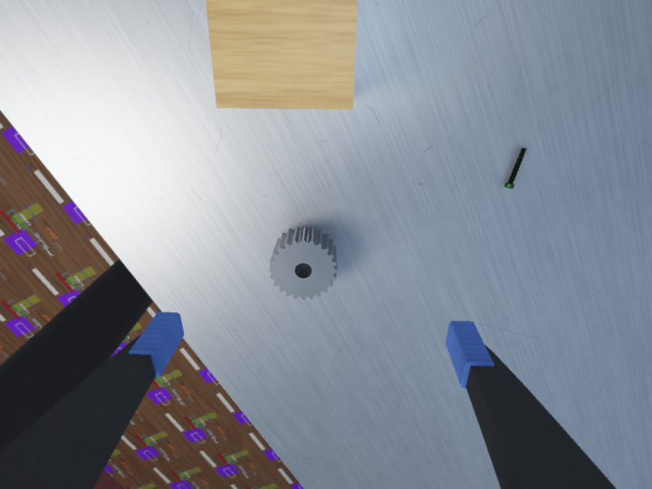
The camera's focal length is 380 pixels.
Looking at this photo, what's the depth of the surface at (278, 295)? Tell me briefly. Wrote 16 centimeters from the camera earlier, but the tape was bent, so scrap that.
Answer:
23.9 centimeters.
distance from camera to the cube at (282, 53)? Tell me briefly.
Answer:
13.6 centimeters or so.
